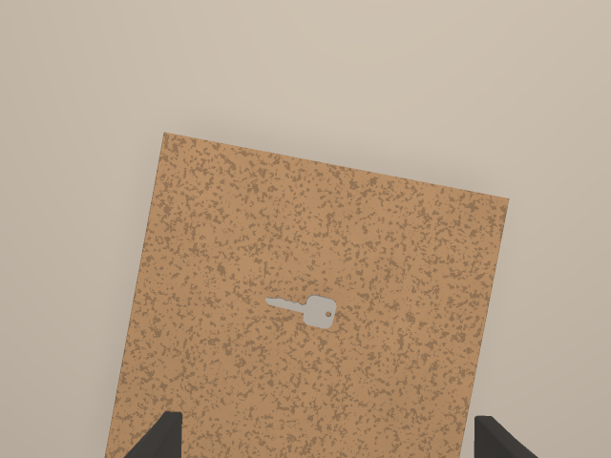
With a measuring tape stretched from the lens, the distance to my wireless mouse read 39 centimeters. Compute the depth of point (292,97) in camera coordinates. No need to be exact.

33 centimeters.

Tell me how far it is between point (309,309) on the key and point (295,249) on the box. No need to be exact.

4 centimeters.

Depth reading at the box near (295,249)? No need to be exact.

29 centimeters.

